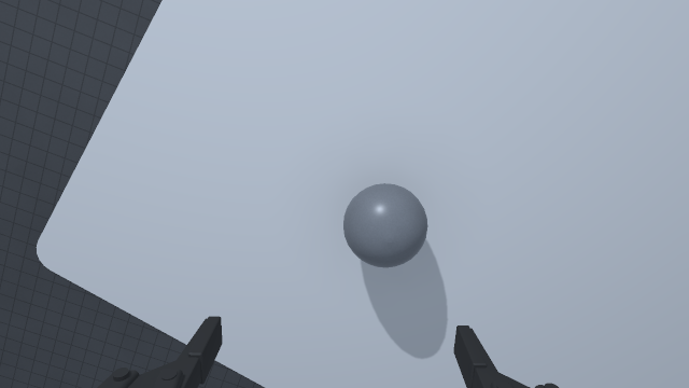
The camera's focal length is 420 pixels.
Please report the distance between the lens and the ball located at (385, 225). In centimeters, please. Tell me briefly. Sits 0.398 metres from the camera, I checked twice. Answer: 39.8 cm from the camera.
